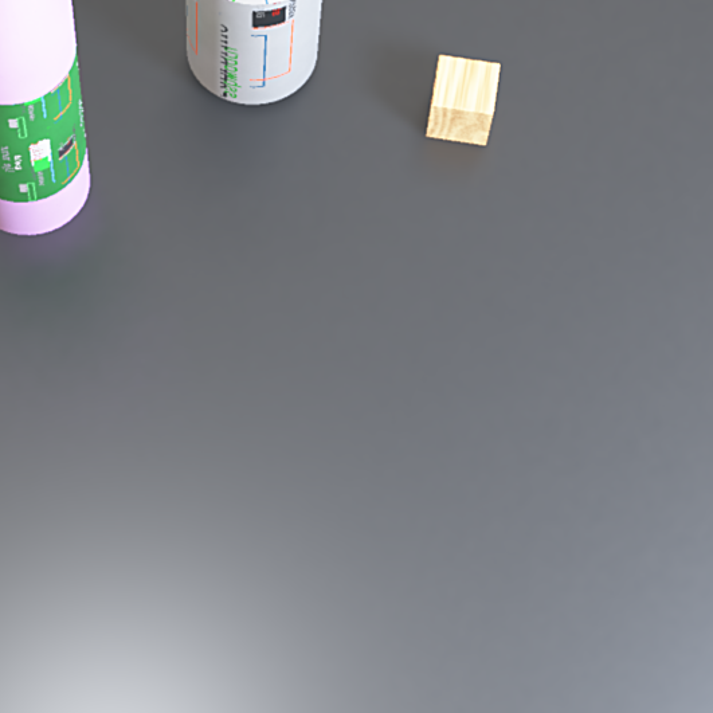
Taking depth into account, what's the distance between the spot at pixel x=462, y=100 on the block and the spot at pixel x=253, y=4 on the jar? Approx. 0.15 metres
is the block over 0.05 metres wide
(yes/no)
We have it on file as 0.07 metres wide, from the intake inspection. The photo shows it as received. Yes
